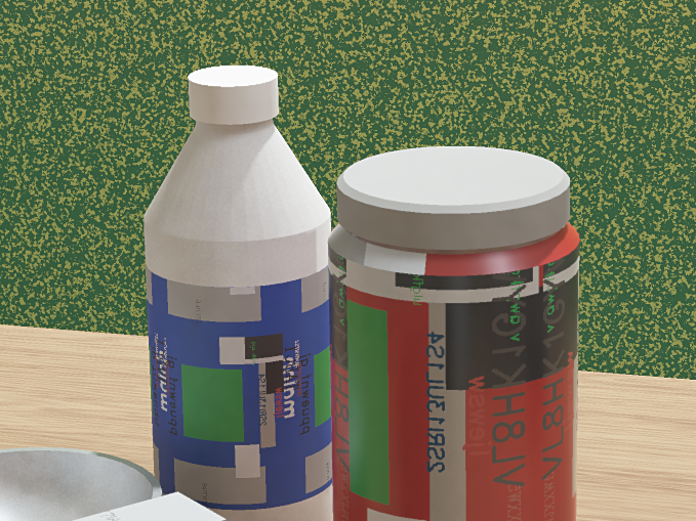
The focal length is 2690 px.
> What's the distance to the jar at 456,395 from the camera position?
79.6 cm
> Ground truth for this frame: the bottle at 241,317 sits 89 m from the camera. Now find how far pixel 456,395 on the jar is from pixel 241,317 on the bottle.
12 cm
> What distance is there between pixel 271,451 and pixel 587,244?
43.5 cm
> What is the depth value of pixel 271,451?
90.9 cm
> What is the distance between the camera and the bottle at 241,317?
It looks closer to 89.3 cm, so I'd double-check that 89 m.
